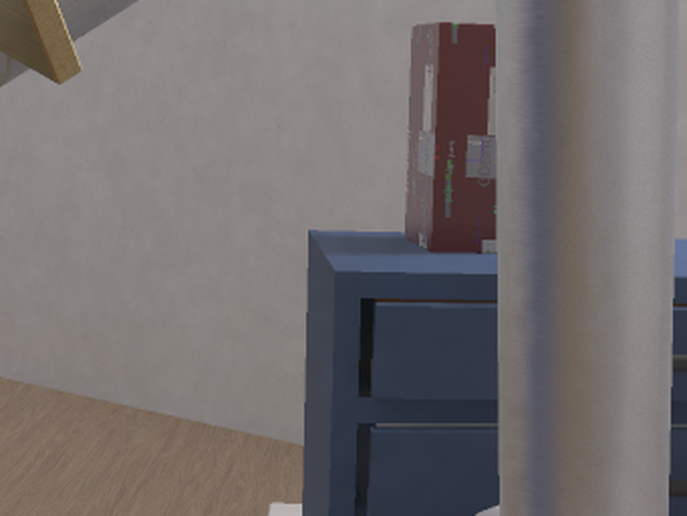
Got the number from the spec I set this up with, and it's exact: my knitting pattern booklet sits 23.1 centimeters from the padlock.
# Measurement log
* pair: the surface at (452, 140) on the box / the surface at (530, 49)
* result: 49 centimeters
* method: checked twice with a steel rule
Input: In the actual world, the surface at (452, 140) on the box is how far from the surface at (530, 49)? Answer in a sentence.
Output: Measured in 3D, the distance from the surface at (452, 140) on the box to the surface at (530, 49) is 49 centimeters.
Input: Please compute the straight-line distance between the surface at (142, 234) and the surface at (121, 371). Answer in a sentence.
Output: The straight-line distance between the surface at (142, 234) and the surface at (121, 371) is 45.1 centimeters.
